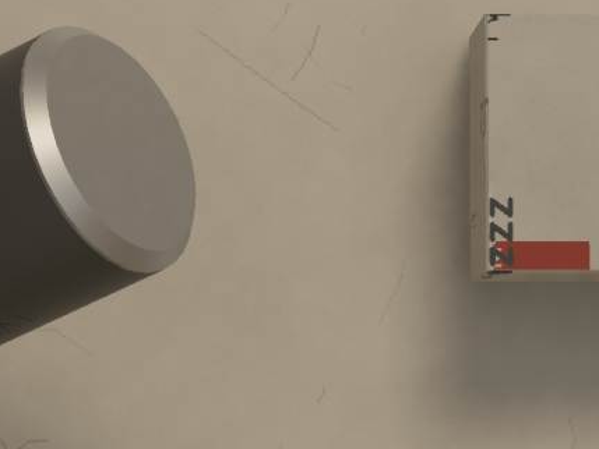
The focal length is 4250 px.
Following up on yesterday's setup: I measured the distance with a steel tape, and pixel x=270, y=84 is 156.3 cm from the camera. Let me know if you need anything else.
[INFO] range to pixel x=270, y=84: 156.3 cm
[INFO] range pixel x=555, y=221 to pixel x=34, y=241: 22.9 cm
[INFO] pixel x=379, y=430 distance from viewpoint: 155.8 cm
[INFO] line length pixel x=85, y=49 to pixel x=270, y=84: 22.8 cm
